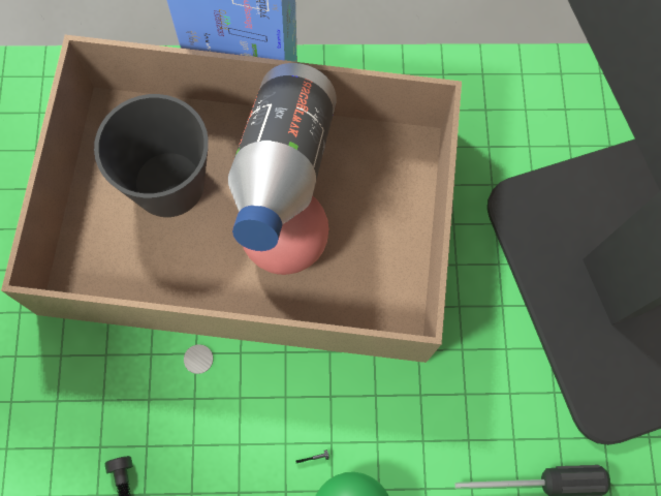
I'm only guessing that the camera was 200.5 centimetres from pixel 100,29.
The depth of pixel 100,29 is 159.9 centimetres.
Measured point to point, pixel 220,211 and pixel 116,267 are 9.2 centimetres apart.
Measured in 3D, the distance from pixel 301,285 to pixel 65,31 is 118.4 centimetres.
